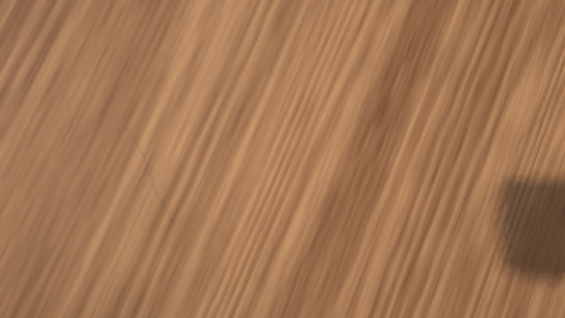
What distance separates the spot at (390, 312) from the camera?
approx. 15 centimetres
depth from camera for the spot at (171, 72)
approx. 14 centimetres
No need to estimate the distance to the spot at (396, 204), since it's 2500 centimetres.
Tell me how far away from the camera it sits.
It looks closer to 15 centimetres, so I'd double-check that 2500 centimetres.
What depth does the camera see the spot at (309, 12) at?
approx. 15 centimetres
